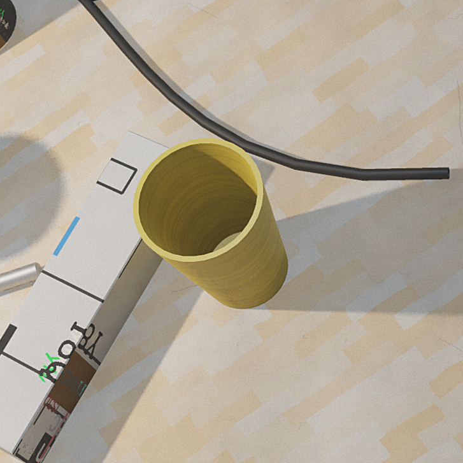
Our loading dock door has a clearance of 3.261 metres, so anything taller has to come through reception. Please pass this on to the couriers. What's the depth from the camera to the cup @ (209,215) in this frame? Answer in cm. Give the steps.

Physical size ≈ 6.7 cm
Opposite edges: (150, 247), (271, 207)
Apparent size = √((271 − 150)² + (247 − 207)²) = 127 px
Focal length ≈ 1530 px
Distance from the camera = focal length × physical size ÷ apparent size = 1530 × 6.7 ÷ 127 = 80.7 cm
